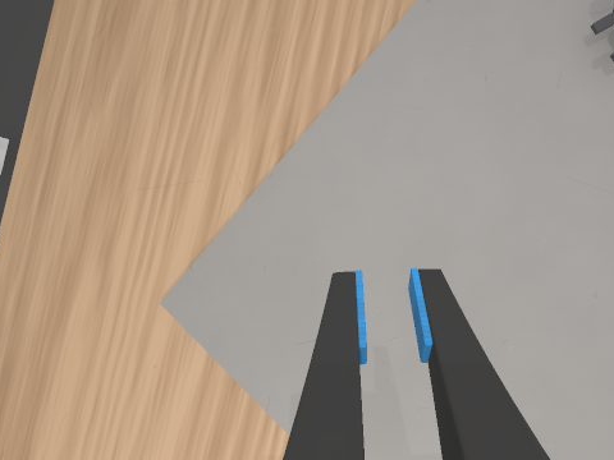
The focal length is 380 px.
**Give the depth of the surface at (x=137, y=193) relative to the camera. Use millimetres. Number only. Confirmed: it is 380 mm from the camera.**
380

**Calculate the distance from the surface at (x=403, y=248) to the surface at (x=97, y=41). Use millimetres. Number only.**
364

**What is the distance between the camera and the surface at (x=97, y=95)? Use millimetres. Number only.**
395

